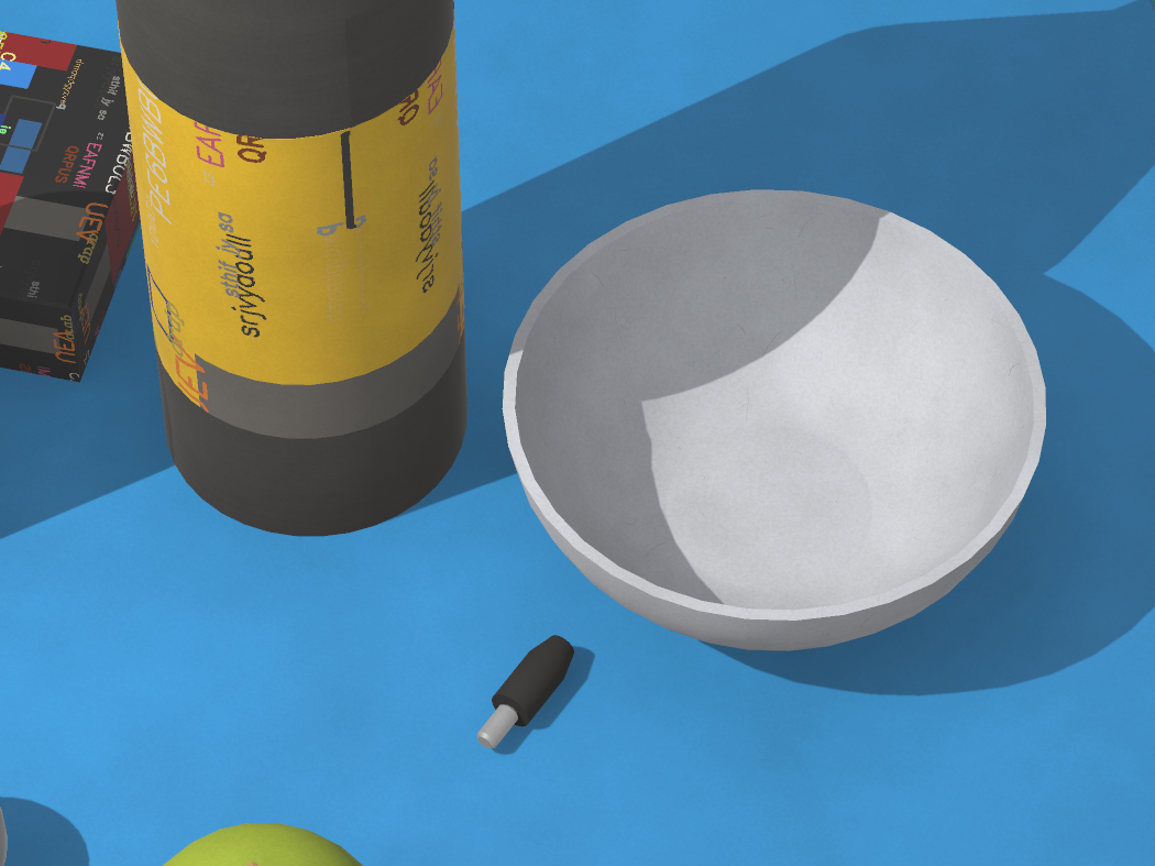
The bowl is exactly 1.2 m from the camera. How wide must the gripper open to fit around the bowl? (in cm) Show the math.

Depth = 120.0 cm (your figure)
Edge pixels: (521, 482), (1036, 353)
Apparent span = sqrt((1036 - 521)^2 + (482 - 353)^2) = 531 px
Focal length ≈ 4900 px
Real span = depth * apparent span / focal length = 120.0 * 531 / 4900 = 13.0 cm
